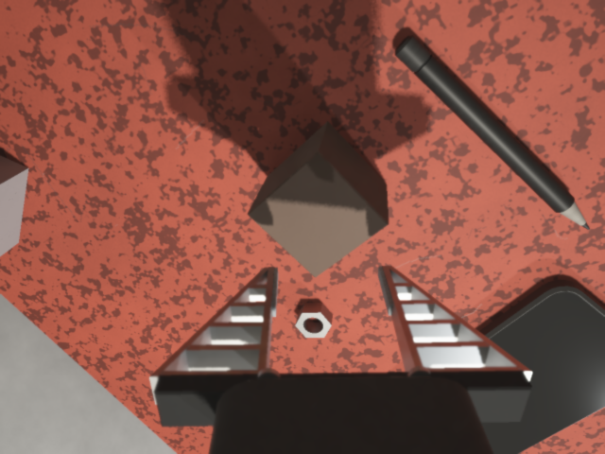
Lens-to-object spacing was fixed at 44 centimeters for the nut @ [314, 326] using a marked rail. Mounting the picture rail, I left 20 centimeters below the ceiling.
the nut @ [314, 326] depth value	44 centimeters
